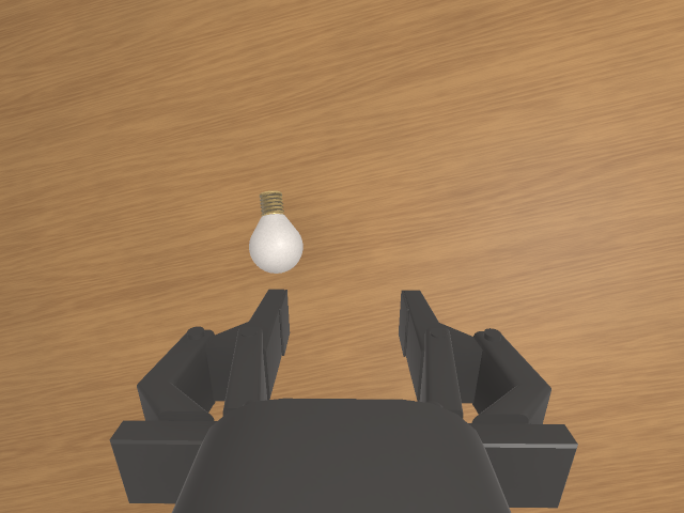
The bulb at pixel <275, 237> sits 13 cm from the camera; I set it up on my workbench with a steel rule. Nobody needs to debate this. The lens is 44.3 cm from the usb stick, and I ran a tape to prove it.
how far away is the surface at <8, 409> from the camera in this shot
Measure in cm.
About 15.7 cm.
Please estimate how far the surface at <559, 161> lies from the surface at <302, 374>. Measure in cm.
About 12.5 cm.
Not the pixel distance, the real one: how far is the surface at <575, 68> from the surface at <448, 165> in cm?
About 5.9 cm.
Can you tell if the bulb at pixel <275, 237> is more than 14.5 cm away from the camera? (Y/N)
N.
